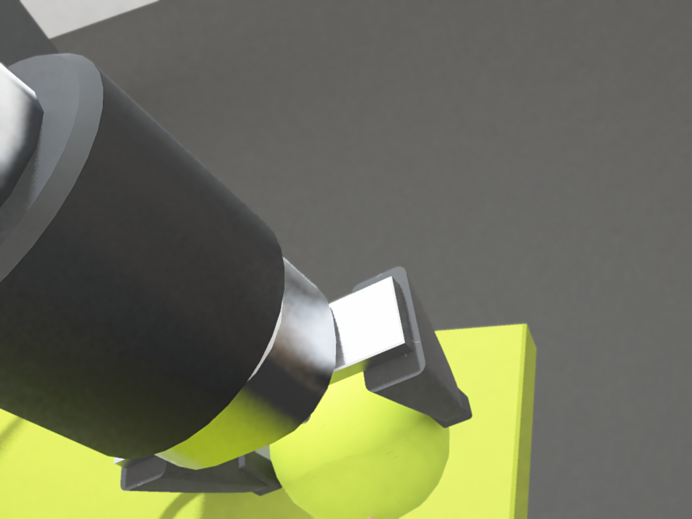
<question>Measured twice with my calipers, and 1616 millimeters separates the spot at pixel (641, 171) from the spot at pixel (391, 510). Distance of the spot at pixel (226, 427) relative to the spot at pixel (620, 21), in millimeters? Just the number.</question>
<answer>2200</answer>
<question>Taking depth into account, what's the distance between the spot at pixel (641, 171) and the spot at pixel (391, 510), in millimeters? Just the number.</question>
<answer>1616</answer>
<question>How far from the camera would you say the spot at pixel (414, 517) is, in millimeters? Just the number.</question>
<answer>431</answer>
